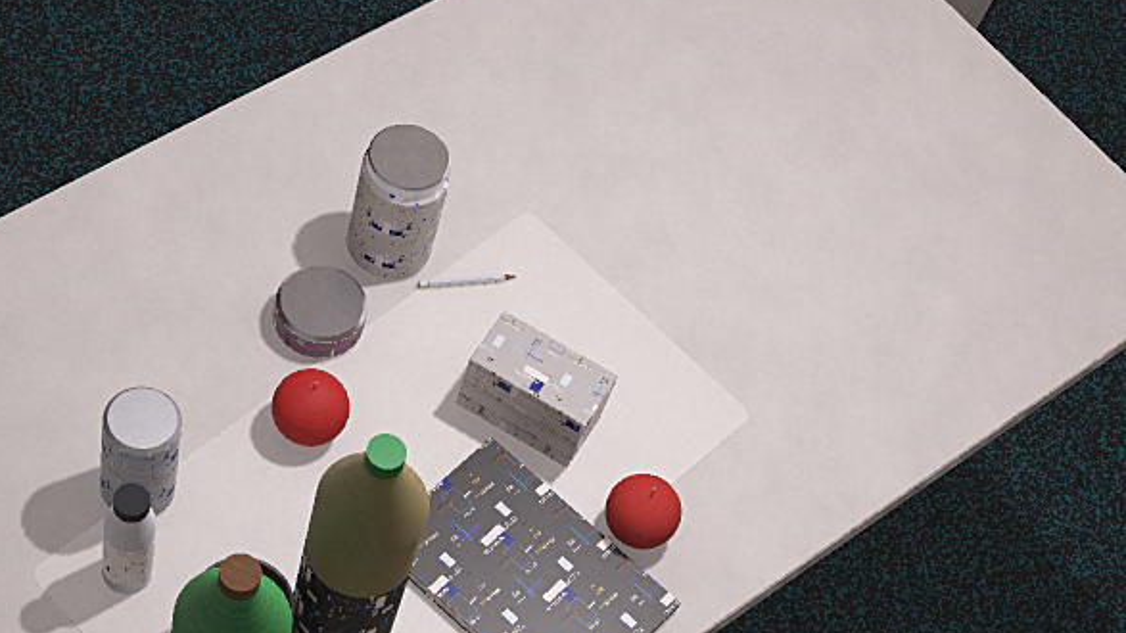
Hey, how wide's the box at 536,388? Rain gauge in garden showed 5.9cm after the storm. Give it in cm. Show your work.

Distance from the camera ≈ 186.8 cm
Edge pixels: (475, 354), (594, 422)
Apparent size = sqrt((594 - 475)^2 + (422 - 354)^2) = 137 px
Focal length ≈ 2110 px
Physical size = distance from the camera * apparent size / focal length = 186.8 * 137 / 2110 = 12.1 cm
